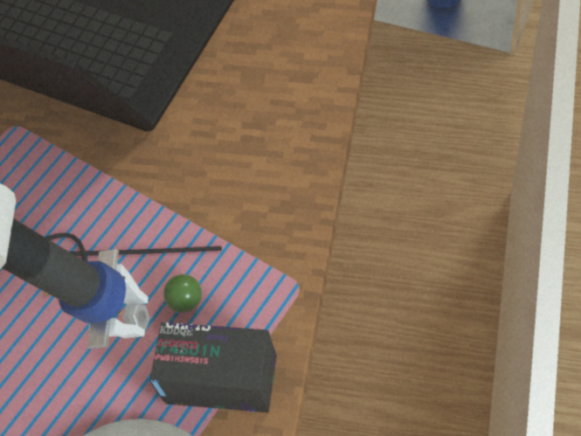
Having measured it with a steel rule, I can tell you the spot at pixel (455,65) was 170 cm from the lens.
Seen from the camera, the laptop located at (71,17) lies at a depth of 108.9 cm.
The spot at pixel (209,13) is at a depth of 107.3 cm.
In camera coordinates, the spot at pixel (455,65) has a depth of 170 cm.
